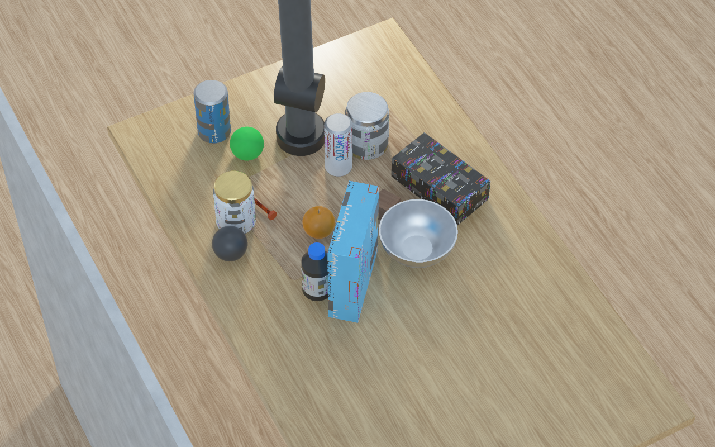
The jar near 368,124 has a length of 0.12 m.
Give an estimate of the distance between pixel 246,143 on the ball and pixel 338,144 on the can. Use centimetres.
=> 17
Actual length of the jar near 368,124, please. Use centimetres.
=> 12
